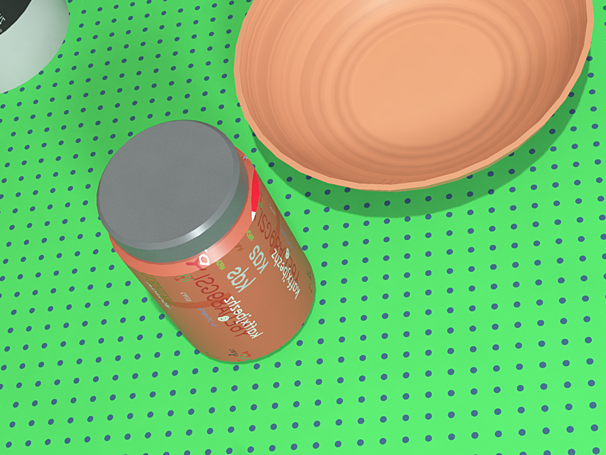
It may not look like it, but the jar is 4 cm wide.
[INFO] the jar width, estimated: 4 cm
